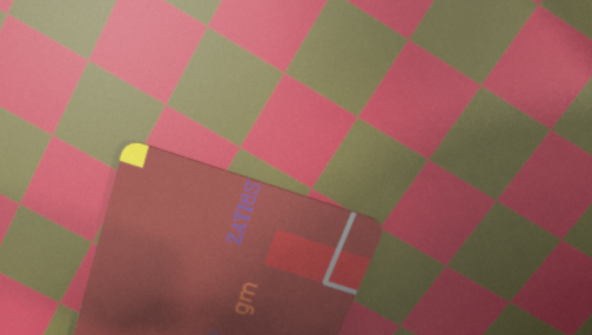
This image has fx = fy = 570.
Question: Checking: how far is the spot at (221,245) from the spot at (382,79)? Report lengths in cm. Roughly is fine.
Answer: about 4 centimeters

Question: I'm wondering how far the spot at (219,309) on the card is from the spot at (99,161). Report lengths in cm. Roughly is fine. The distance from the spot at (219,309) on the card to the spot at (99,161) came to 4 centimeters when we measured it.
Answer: 4 centimeters

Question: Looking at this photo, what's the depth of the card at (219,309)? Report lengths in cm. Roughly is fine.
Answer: about 12 centimeters

